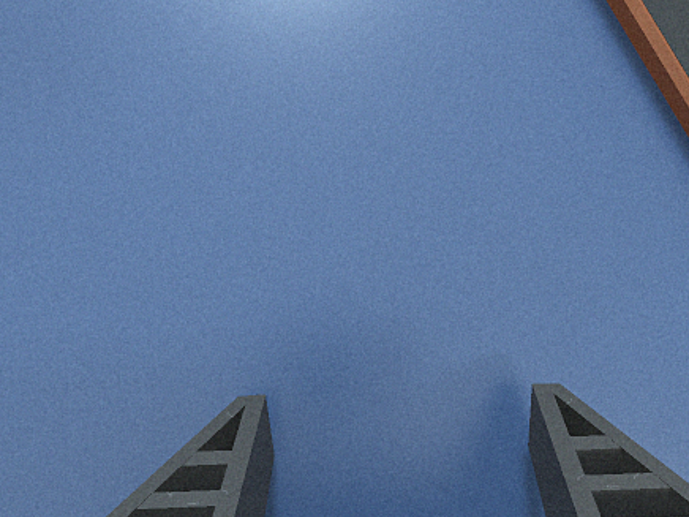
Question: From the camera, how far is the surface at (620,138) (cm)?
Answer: 13.5 cm.

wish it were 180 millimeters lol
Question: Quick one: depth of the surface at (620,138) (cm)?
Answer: 13.5 cm.

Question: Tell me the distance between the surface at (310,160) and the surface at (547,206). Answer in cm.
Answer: 4.5 cm.

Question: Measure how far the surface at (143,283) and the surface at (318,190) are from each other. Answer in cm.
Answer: 3.5 cm.

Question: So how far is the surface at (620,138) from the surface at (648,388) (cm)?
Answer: 4.7 cm.

